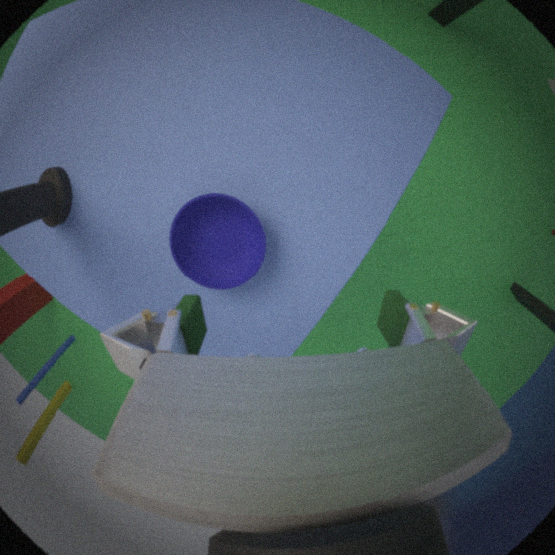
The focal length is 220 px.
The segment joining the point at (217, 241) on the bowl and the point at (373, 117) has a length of 21.4 centimetres.
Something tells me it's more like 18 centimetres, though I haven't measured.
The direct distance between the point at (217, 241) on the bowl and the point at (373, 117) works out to 21.4 centimetres.
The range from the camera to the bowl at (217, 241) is 23.2 centimetres.
